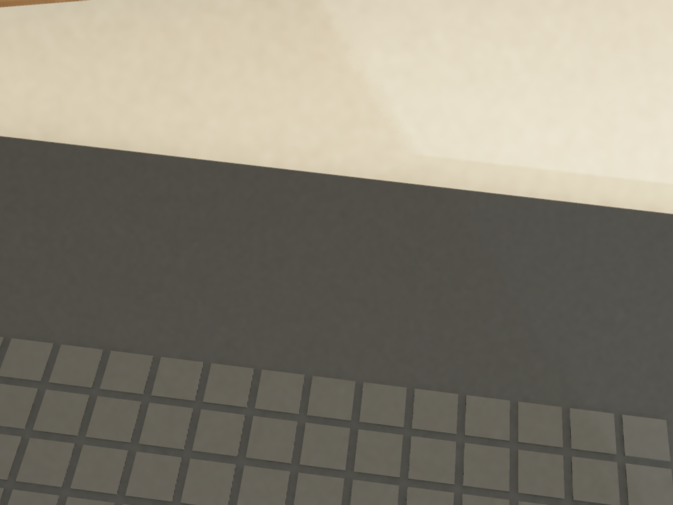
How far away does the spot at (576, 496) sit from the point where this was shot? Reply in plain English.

Somewhere near 320mm.

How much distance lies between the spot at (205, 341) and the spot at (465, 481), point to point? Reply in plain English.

It comes to 108mm.

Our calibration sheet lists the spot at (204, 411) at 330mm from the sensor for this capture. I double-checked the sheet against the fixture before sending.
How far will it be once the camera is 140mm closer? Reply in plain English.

It works out to 190mm.

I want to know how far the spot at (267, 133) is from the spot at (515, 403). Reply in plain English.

I get 172mm.

